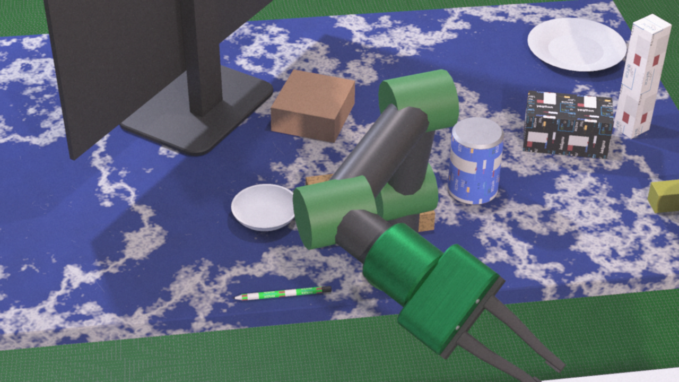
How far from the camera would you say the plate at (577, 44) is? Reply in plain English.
Seen from the camera, the plate at (577, 44) lies at a depth of 6.9 ft.

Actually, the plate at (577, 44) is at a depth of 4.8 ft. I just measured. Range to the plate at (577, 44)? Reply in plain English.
The camera sees the plate at (577, 44) at a depth of 4.8 ft.

